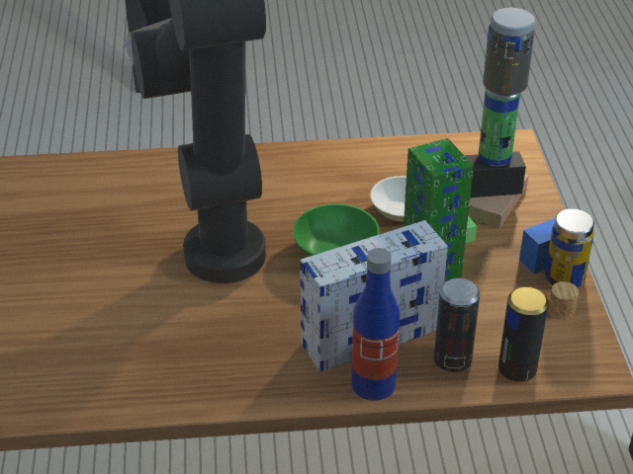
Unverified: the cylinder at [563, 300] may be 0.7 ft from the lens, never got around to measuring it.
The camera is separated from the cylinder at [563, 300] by 5.5 ft.
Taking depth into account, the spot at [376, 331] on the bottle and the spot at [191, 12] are 1.5 ft apart.
